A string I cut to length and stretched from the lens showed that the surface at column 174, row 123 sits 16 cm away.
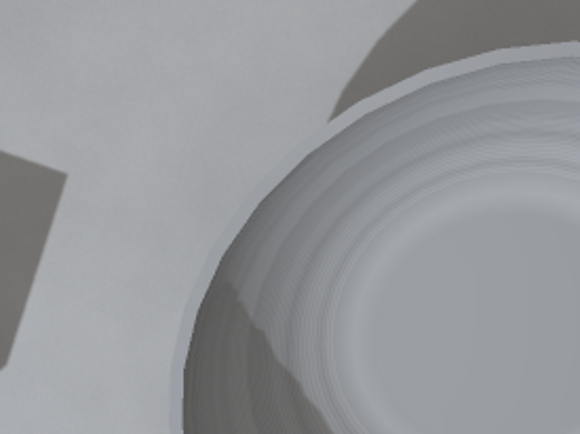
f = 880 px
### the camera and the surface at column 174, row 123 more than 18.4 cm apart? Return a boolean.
false

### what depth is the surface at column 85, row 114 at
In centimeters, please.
approximately 15.9 cm

